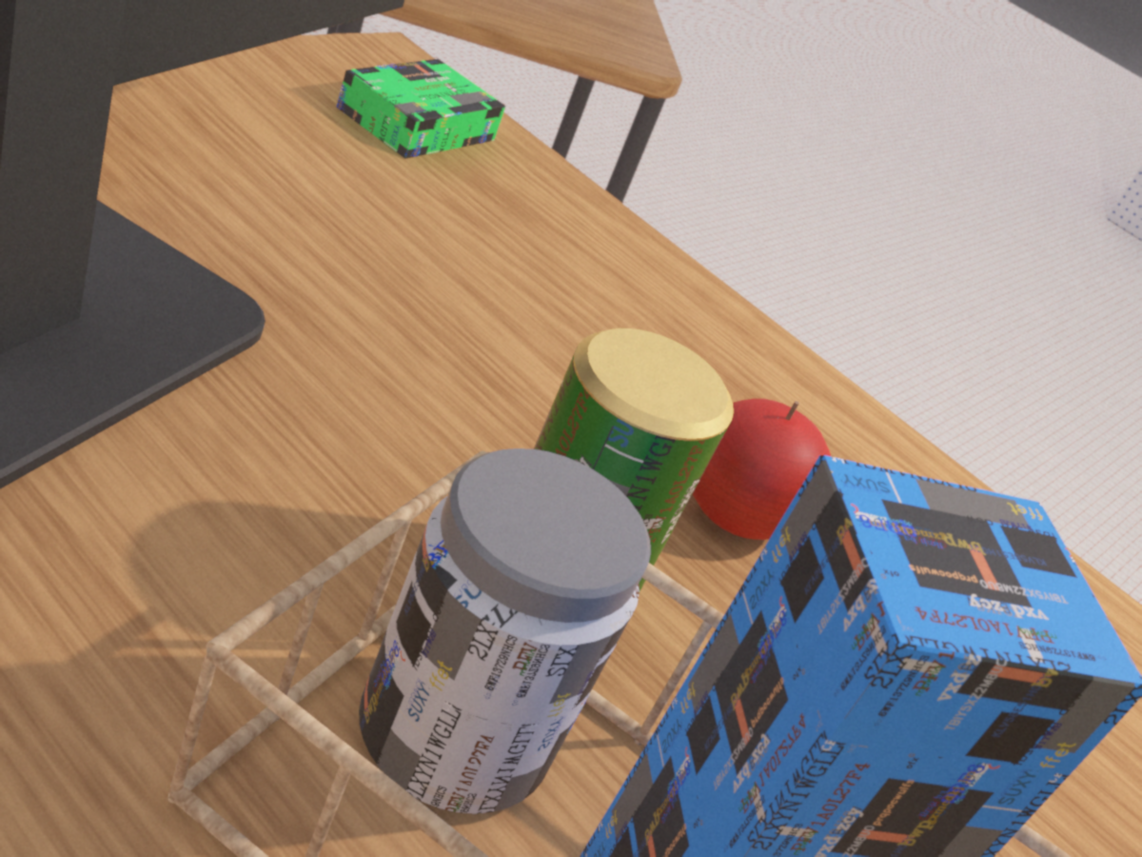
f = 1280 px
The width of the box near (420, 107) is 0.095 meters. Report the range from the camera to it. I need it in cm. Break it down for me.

Physical size ≈ 9.5 cm (given)
Endpoints: (351, 117), (496, 99)
Apparent size = √((496 − 351)² + (117 − 99)²) = 146 px
Depth = focal length × physical size / apparent size = 1280 × 9.5 / 146 = 83.3 cm
